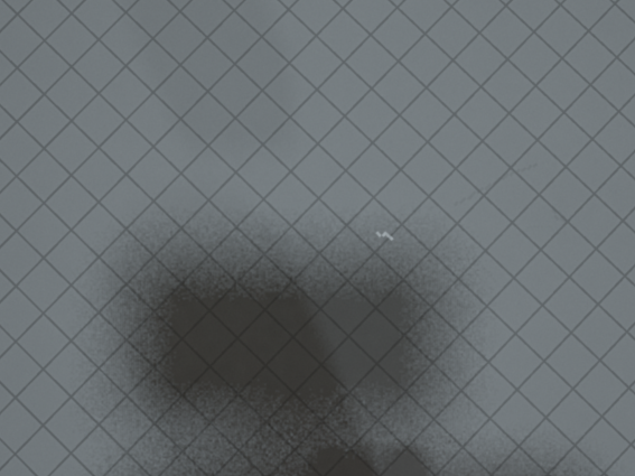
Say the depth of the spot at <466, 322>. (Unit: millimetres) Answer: Roughly 176 mm.
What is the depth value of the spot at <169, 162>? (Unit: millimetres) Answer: Roughly 179 mm.
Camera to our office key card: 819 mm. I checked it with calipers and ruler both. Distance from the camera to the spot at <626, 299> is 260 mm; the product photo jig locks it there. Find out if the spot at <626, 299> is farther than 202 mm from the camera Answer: Yes.
